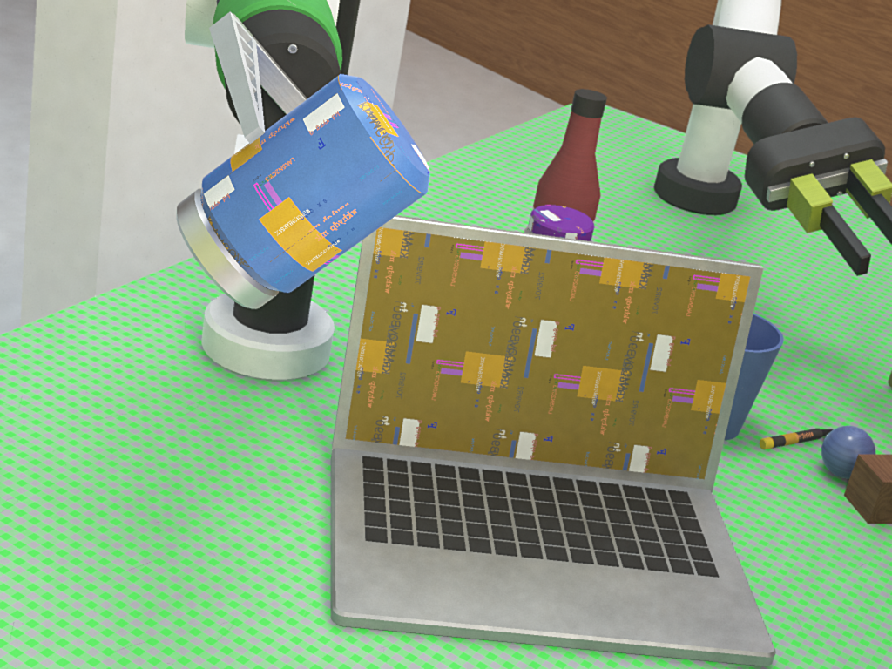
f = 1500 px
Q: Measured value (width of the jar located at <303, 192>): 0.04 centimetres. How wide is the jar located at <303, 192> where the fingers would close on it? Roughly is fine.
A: 0.04 centimetres can't be right. It looks like about 7 centimetres.
